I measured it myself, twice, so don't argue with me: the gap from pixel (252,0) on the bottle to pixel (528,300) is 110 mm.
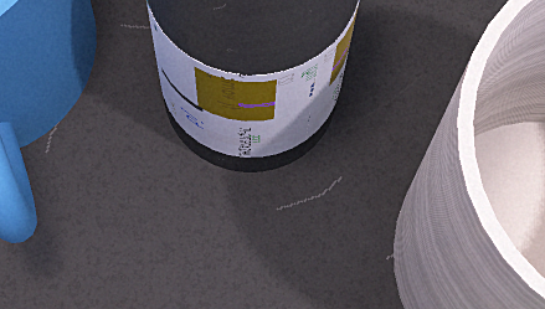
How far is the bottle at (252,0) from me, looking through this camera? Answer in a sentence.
The bottle at (252,0) sits 363 mm from the camera.
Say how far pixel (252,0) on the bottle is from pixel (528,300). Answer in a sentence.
Going straight from pixel (252,0) on the bottle to pixel (528,300) covers 110 mm.
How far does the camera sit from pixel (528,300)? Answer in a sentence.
The distance between the lens and pixel (528,300) is 345 mm.
